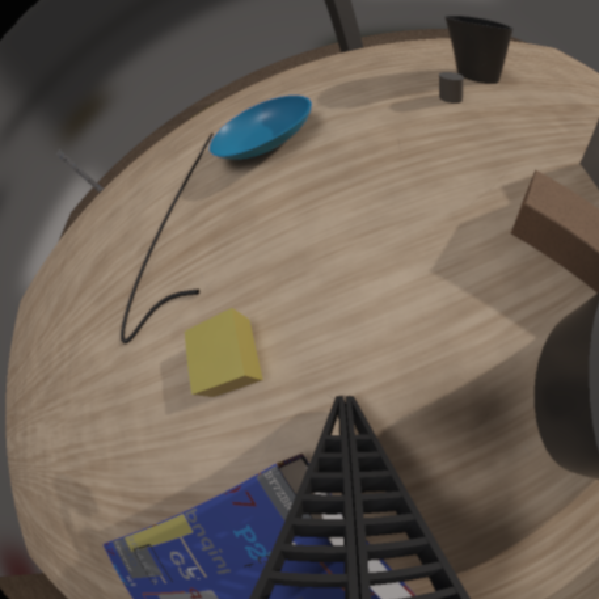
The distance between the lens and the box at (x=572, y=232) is 8.2 centimeters.
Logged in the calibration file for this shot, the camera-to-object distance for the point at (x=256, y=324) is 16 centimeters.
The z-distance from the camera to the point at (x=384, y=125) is 20 centimeters.
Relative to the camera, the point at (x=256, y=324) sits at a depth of 16 centimeters.
